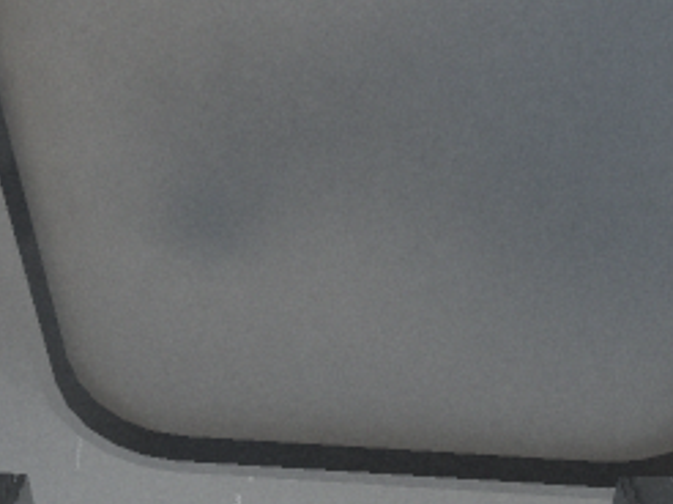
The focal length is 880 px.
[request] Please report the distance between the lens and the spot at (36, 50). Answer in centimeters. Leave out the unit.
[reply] 14.2
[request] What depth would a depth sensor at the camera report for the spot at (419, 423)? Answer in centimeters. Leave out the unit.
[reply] 18.4
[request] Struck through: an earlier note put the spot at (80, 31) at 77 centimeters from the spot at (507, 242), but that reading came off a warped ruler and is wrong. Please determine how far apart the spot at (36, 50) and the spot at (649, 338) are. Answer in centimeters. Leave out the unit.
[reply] 11.9
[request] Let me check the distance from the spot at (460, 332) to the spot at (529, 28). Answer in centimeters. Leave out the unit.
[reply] 6.1
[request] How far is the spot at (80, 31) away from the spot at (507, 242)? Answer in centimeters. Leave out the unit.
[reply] 7.8
